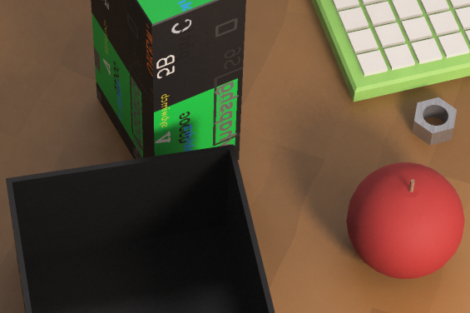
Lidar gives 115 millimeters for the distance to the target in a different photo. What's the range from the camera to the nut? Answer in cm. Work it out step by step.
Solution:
Physical size ≈ 2.5 cm
Edge pixels: (414, 117), (453, 125)
Apparent size = √((453 − 414)² + (125 − 117)²) = 40 px
Focal length ≈ 1790 px
Depth = focal length × physical size ÷ apparent size = 1790 × 2.5 ÷ 40 = 111.9 cm
